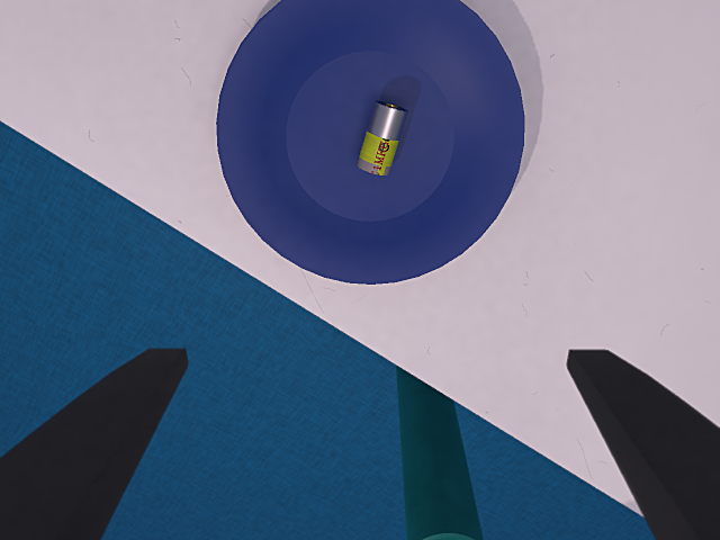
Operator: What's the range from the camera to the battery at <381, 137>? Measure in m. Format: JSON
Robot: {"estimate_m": 0.384}
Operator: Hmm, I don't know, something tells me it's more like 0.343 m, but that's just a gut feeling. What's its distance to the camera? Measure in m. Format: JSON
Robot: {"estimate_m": 0.384}
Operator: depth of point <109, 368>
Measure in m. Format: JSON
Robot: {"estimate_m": 1.59}
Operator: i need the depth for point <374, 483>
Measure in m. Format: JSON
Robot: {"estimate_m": 1.76}
